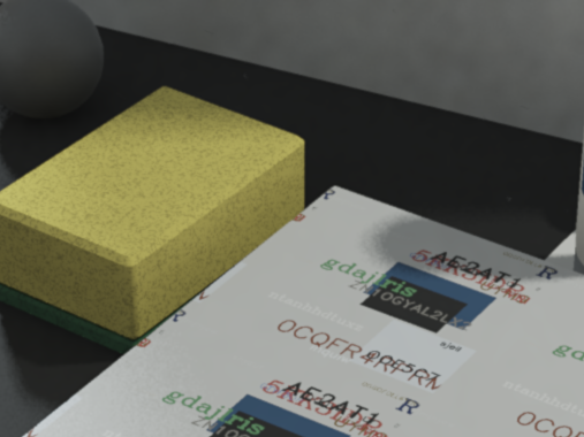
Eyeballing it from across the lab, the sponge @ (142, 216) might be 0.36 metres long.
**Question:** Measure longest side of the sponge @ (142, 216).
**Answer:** Around 0.093 metres long.

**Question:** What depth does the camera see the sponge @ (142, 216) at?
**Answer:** Roughly 0.676 metres from the viewpoint.

